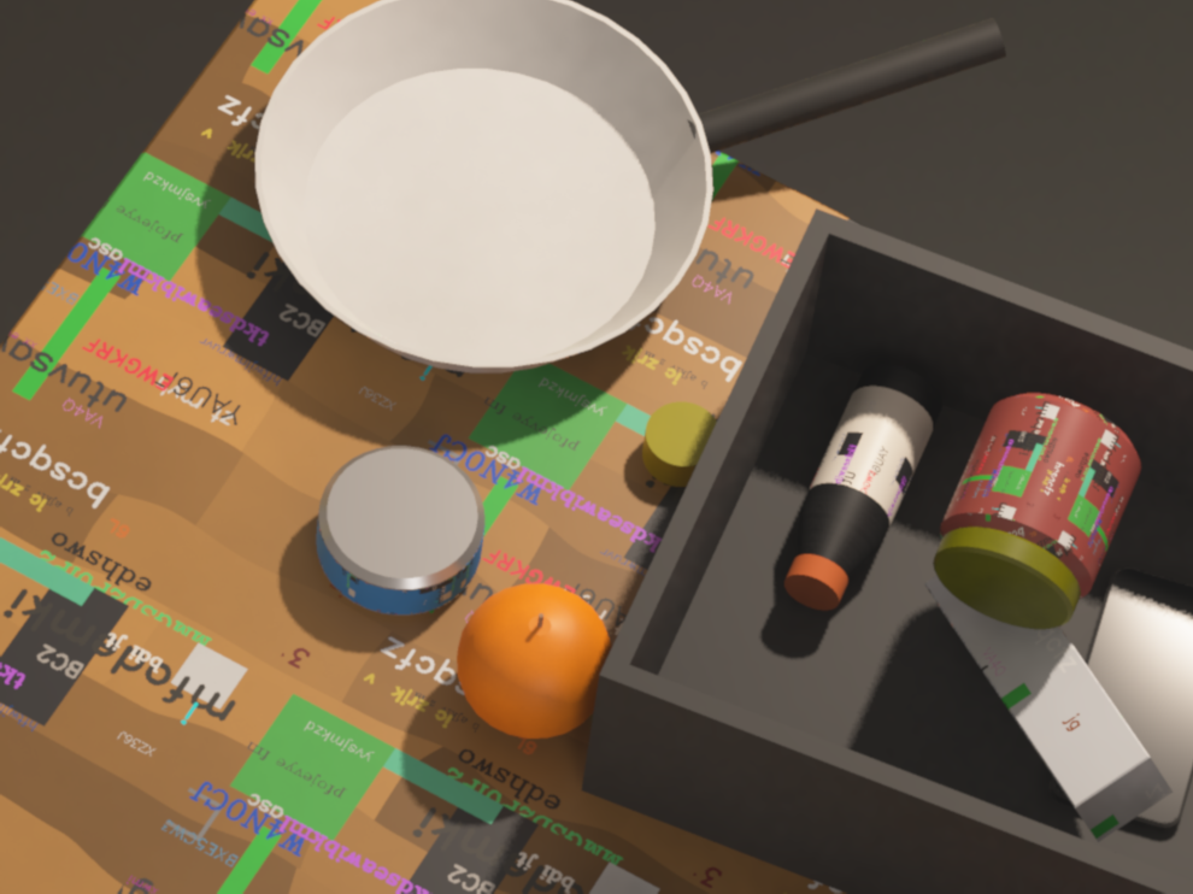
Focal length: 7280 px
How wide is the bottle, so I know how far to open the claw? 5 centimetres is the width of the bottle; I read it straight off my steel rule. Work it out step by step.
Physical size ≈ 5.0 cm (from the question)
Answer: 5.0 cm
